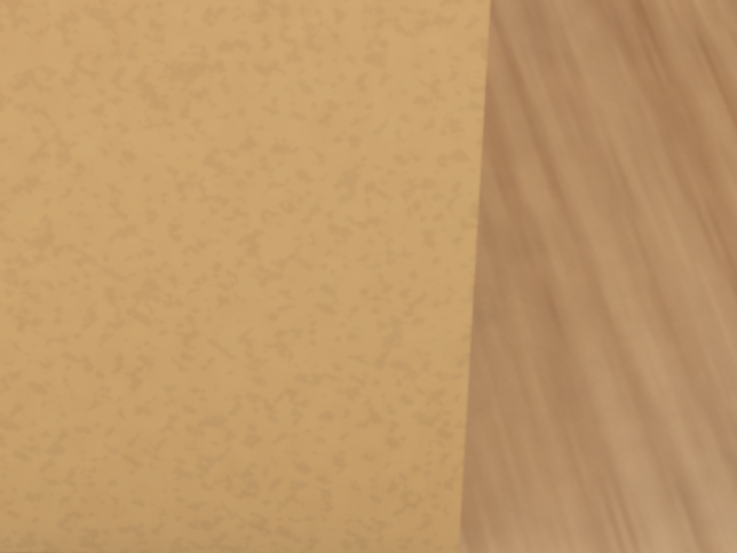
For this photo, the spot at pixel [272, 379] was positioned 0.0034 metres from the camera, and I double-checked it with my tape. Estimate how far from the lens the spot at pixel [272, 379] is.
Roughly 0.722 metres. The 0.0034 metres figure must have the wrong number or unit.

